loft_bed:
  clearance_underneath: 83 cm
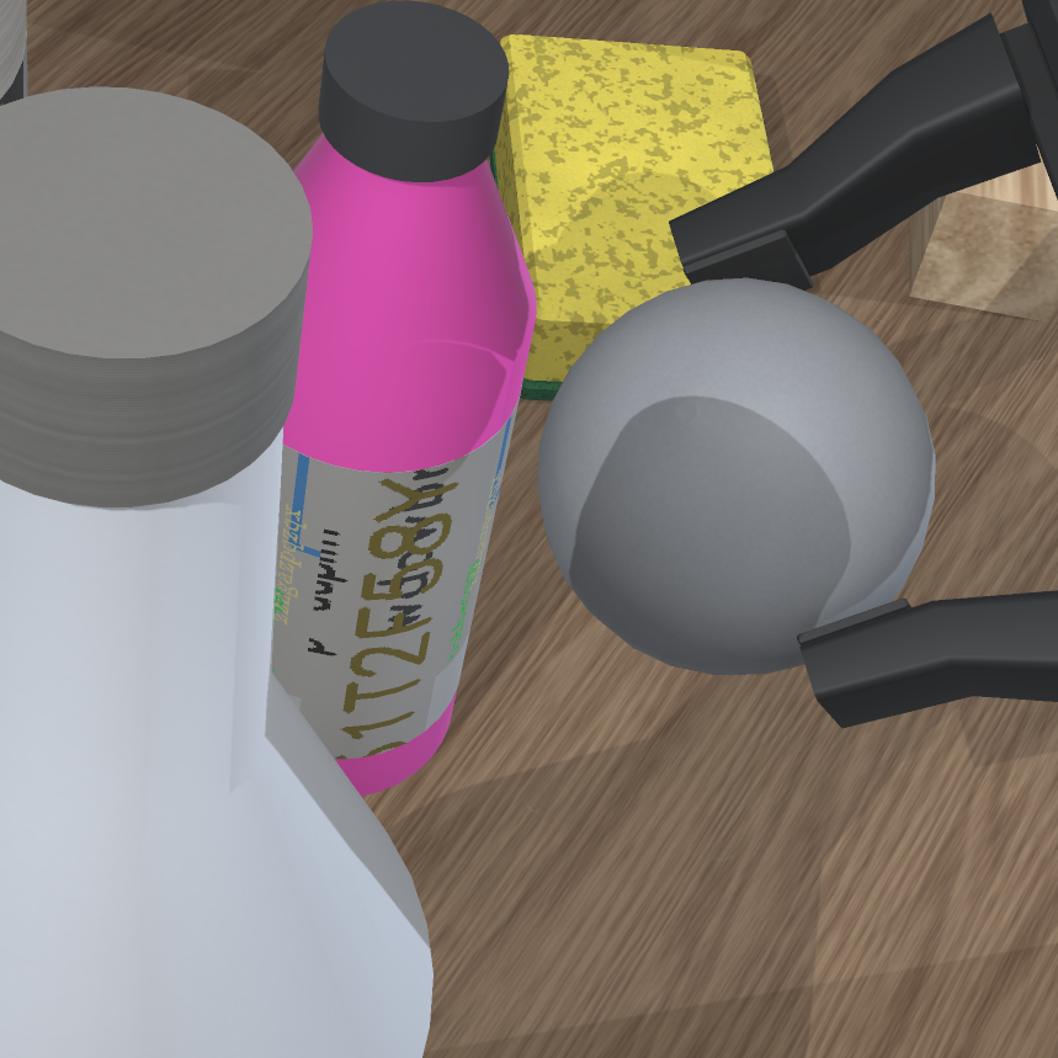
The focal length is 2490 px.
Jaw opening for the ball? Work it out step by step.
Distance ≈ 40.5 cm
Opposite edges: (574, 591), (894, 358)
Span in pixels = √((894 − 574)² + (591 − 358)²) = 396 px
Actual span = distance × span in pixels / focal length = 40.5 × 396 / 2490 = 6.4 cm
